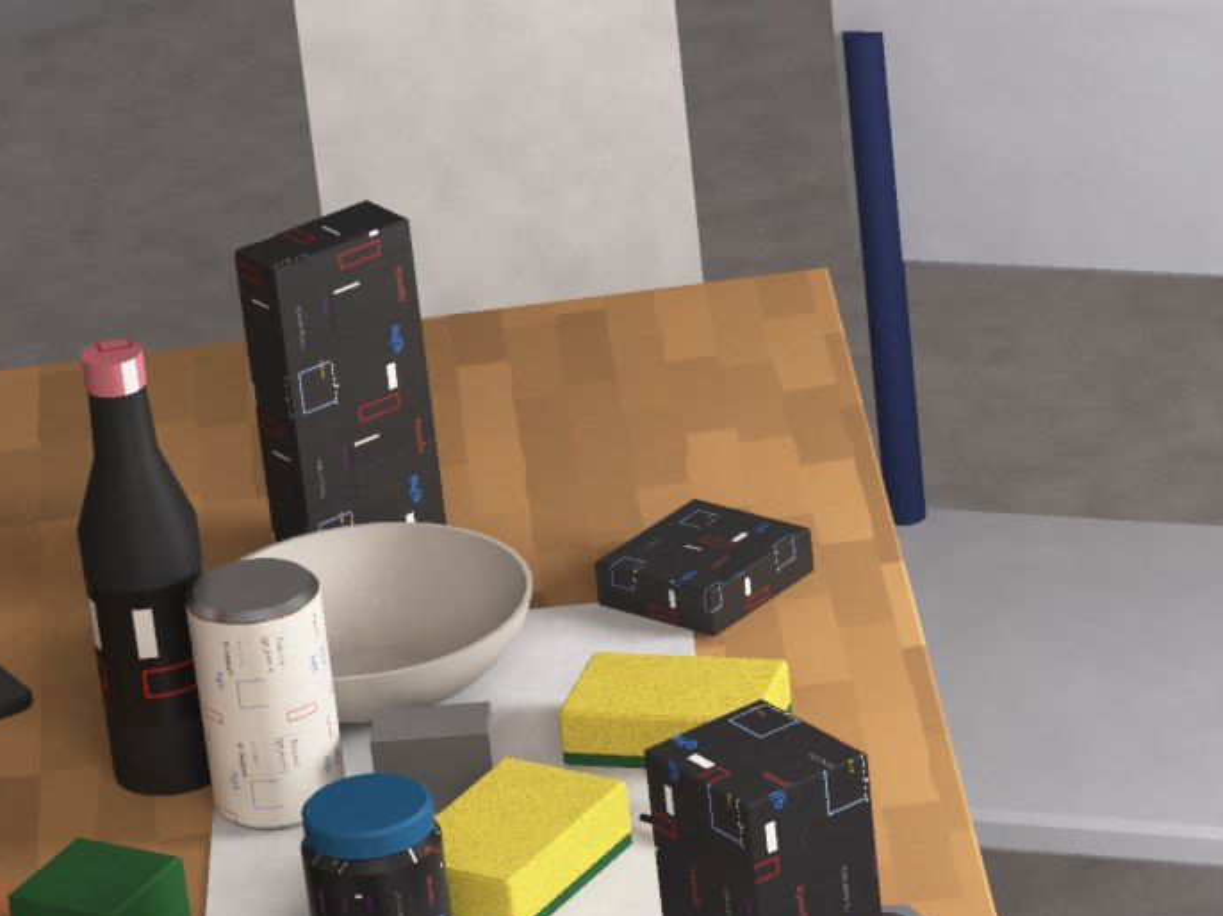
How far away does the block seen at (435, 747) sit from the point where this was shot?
3.27 meters.
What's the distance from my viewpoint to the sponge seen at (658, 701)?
About 3.31 meters from the camera.
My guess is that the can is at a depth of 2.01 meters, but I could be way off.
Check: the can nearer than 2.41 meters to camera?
no
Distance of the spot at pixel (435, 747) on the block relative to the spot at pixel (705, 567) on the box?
Just about 0.24 meters.
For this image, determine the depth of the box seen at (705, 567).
It's 3.44 meters away.
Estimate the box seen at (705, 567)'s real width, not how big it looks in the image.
Just about 0.09 meters.
